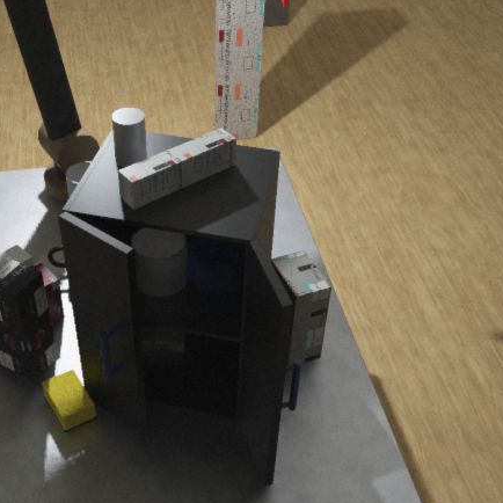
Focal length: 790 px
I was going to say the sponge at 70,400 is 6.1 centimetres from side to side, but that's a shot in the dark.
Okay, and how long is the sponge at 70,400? 9.2 centimetres.
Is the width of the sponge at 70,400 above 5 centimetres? Yep.
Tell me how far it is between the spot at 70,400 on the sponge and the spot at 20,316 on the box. 15.6 centimetres.
